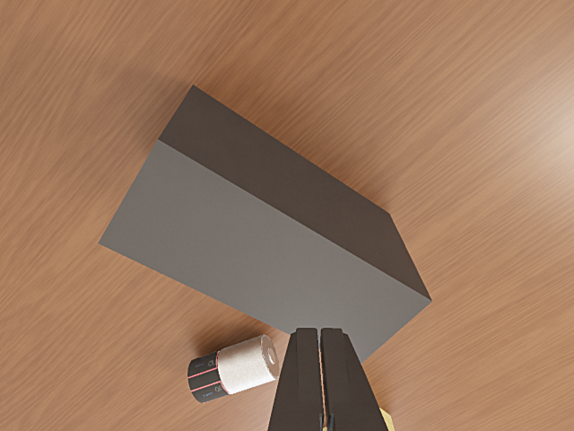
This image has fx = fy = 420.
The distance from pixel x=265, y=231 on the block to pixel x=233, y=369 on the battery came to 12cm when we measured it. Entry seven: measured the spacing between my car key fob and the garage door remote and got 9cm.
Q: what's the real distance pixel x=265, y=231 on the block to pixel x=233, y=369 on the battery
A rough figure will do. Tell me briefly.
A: I'll go with the given 12cm.
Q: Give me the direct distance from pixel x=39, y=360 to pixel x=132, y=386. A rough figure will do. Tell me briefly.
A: 5cm
